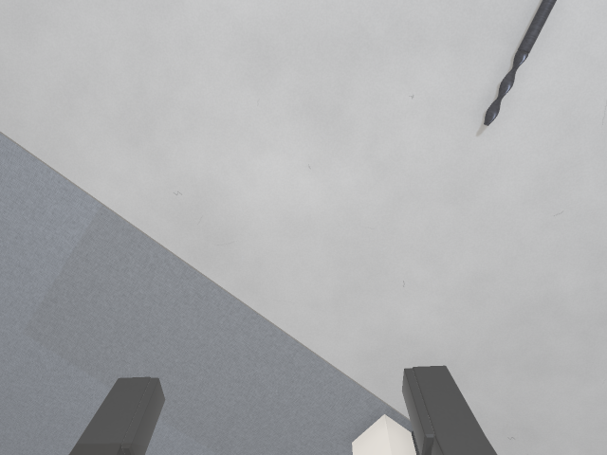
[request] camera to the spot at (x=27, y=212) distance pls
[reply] Depth: 109.8 cm.
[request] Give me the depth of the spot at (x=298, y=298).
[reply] Around 19.9 cm.
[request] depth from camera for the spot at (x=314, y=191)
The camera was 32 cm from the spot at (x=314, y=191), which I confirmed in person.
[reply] The answer is 32 cm.
